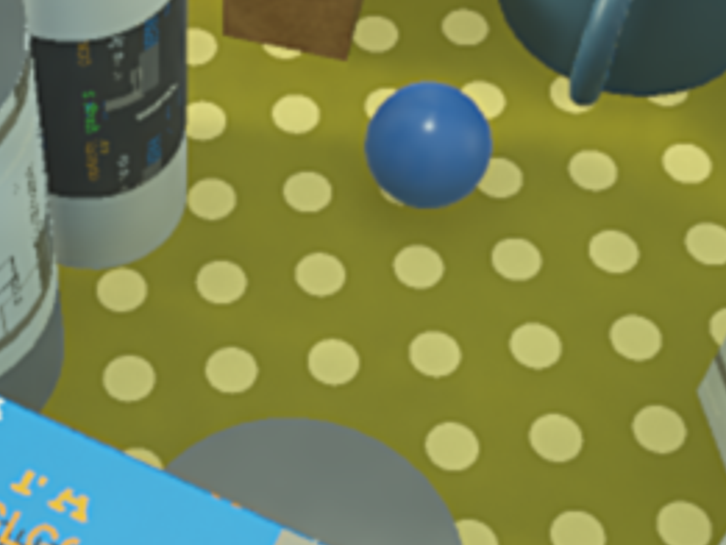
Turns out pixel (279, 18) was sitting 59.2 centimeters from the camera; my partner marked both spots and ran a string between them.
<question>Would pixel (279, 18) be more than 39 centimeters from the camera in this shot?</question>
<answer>Yes</answer>
